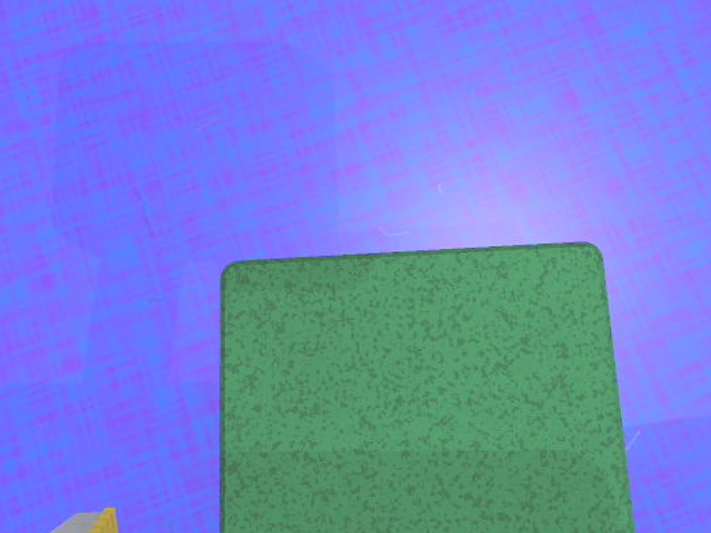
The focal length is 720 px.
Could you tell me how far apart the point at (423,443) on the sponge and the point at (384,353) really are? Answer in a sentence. Going straight from the point at (423,443) on the sponge to the point at (384,353) covers 1.4cm.
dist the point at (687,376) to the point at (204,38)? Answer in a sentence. Measured point to point, the point at (687,376) and the point at (204,38) are 11.7cm apart.
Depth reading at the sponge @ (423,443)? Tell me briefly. The distance between the lens and the sponge @ (423,443) is 10cm.
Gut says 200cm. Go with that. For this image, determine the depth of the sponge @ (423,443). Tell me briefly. The sponge @ (423,443) has a depth from the camera of 10cm.
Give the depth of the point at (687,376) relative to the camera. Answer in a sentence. The distance from the camera to the point at (687,376) is 13cm.
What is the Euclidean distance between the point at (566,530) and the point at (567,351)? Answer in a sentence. Going straight from the point at (566,530) to the point at (567,351) covers 2.4cm.
